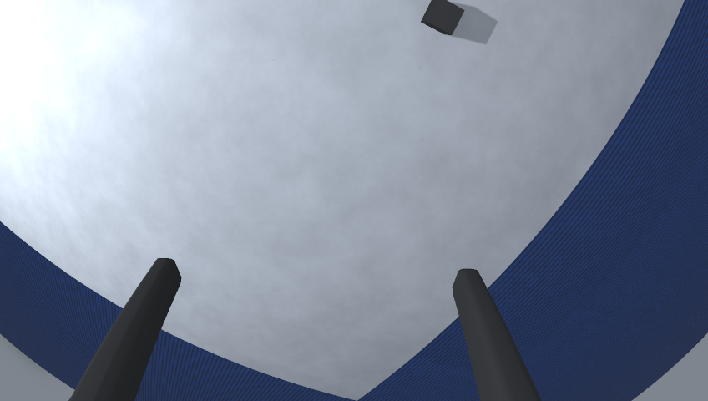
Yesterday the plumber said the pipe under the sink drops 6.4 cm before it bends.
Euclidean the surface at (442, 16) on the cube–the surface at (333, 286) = 35.9 cm
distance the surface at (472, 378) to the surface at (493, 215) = 180.4 cm
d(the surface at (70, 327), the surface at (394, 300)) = 267.8 cm
